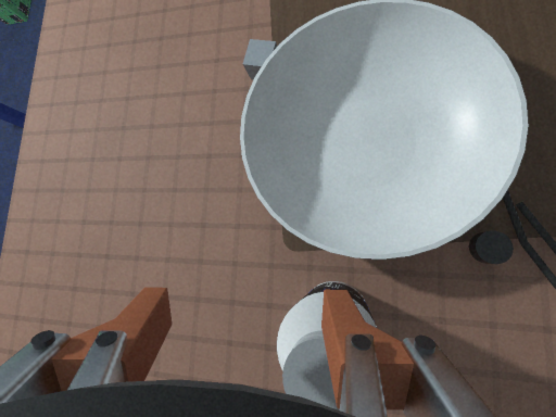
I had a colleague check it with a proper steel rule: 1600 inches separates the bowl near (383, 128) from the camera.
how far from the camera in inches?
It looks closer to 10 inches, so I'd double-check that 1600 inches.
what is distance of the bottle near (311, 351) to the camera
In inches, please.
4.6 inches.
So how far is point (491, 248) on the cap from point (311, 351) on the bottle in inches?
6.8 inches.
